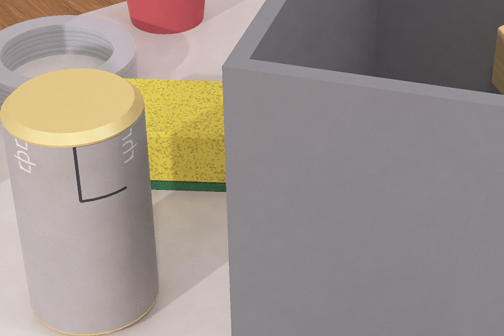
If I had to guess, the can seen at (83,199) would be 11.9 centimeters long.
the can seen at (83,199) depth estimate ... 51.6 centimeters.
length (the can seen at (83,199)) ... 13.3 centimeters.
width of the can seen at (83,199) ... 6.4 centimeters.
